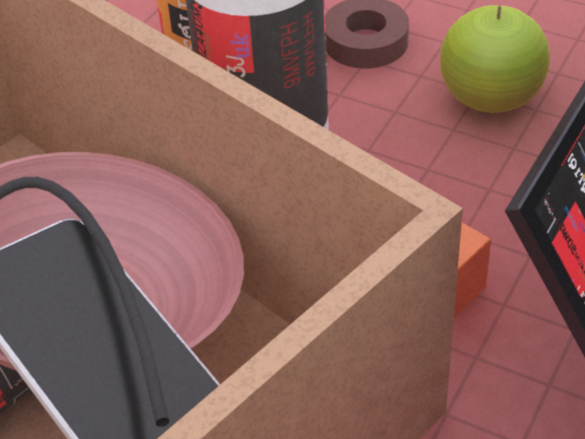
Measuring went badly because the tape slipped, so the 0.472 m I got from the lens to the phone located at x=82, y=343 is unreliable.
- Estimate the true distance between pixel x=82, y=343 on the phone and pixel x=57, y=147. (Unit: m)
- 0.282 m.
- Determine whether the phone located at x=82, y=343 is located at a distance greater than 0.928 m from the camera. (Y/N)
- N.
